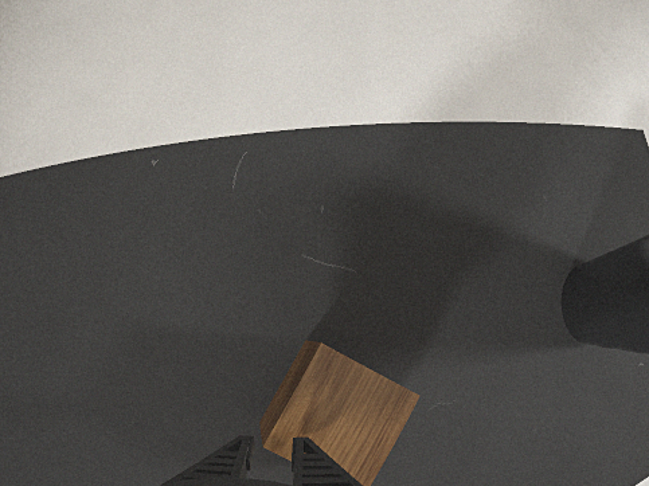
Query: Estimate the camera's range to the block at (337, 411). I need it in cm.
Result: 16
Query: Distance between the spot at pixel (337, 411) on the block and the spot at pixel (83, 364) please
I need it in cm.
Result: 13
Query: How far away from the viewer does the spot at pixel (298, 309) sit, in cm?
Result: 21.2
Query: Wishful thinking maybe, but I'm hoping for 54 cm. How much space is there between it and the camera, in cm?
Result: 21.2
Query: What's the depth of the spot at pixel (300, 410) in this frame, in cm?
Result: 15.7
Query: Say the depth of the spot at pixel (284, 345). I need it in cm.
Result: 20.7
